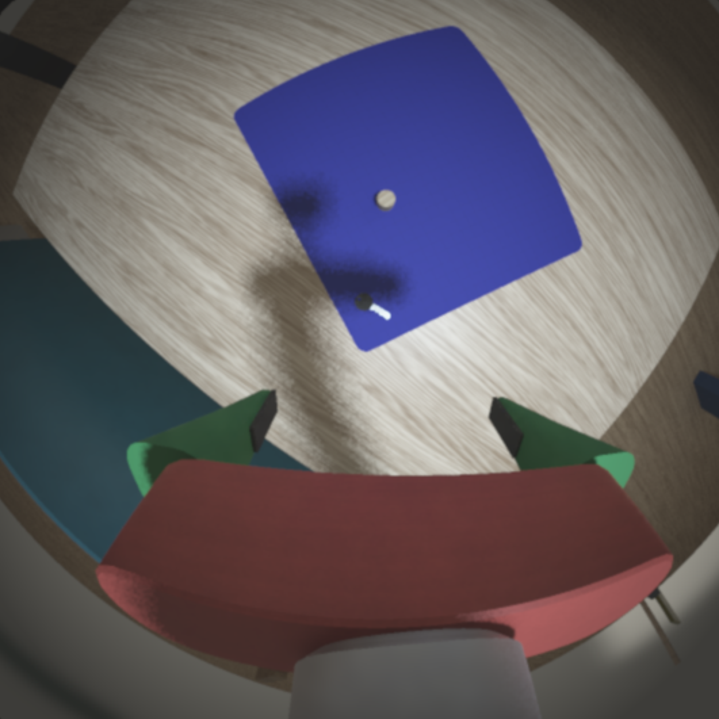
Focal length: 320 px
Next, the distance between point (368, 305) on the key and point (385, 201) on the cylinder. 13 centimetres
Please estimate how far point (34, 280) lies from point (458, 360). 91 centimetres
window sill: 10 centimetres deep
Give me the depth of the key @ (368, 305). 41 centimetres
